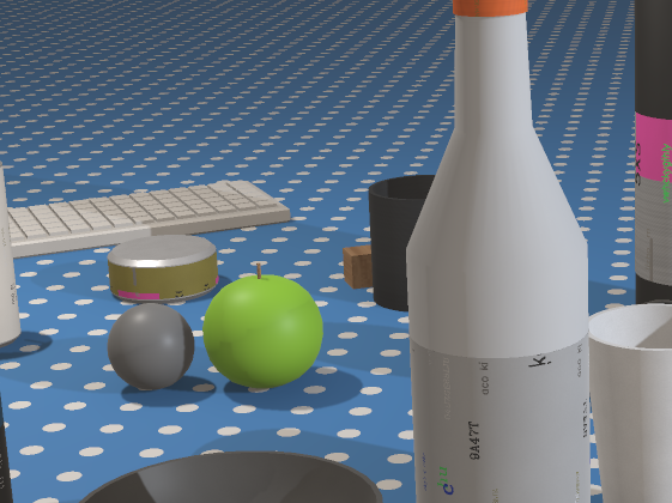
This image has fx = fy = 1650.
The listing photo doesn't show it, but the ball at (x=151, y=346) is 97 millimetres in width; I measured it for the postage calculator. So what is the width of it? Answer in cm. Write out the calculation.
True span = 9.7 cm, as given
So the width is 9.7 cm.
